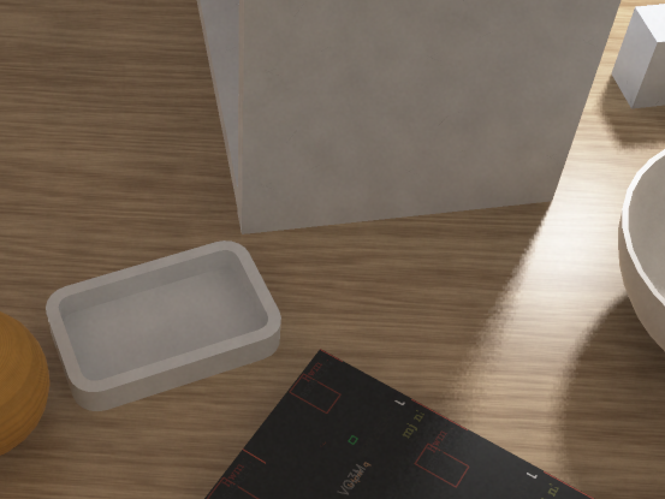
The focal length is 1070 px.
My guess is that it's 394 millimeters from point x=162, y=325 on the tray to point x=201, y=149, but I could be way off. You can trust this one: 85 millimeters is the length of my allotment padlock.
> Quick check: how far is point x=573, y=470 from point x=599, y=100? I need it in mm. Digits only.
299
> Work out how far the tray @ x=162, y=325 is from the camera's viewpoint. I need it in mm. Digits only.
614
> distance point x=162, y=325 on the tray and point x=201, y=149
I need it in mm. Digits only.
149
